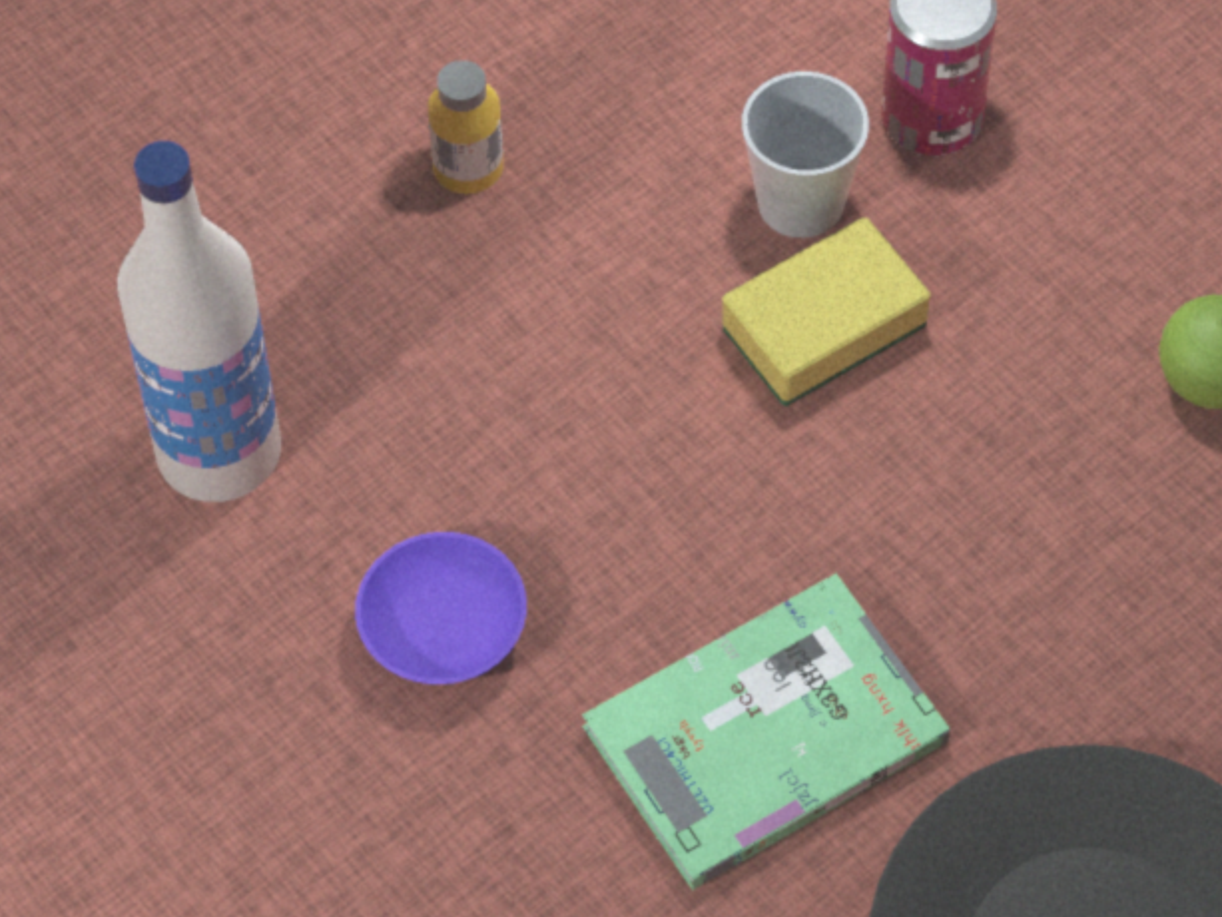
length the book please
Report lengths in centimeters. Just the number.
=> 18
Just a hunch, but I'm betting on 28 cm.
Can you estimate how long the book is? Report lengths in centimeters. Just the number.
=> 18
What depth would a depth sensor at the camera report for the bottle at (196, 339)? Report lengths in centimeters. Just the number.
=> 205
